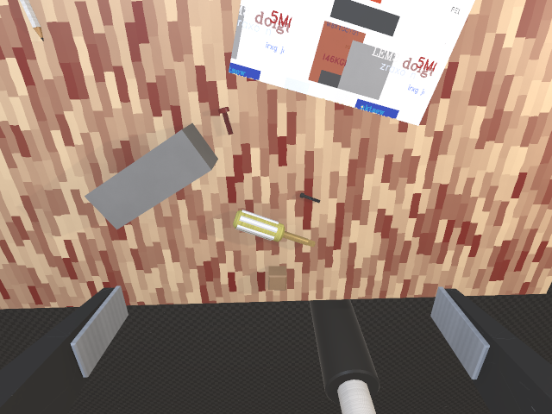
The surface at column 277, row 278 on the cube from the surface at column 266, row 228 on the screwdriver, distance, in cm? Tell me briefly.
I'd say 7.4 centimetres.
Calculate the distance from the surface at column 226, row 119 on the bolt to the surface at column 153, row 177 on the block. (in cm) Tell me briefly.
9.4 centimetres
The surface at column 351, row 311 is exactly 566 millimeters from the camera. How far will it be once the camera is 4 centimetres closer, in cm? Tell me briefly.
Going by the figure you gave, it's 52.6 centimetres.
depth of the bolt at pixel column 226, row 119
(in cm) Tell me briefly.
Depth: 29.5 centimetres.
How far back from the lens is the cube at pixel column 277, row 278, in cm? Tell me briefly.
Depth: 36.1 centimetres.
